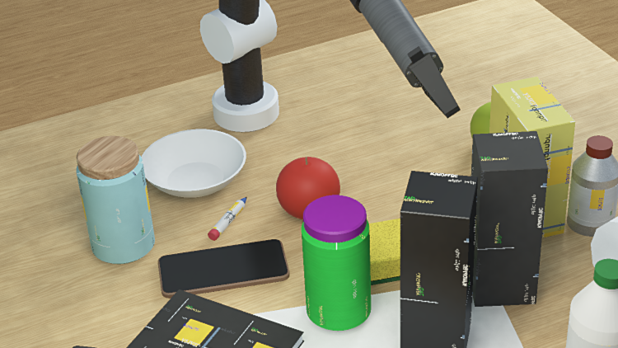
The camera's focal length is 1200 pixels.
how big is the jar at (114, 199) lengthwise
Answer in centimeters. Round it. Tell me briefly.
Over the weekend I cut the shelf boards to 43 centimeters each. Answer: Somewhere around 15 centimeters.
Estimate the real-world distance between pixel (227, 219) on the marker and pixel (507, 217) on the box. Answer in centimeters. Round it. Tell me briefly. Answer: It comes to 38 centimeters.
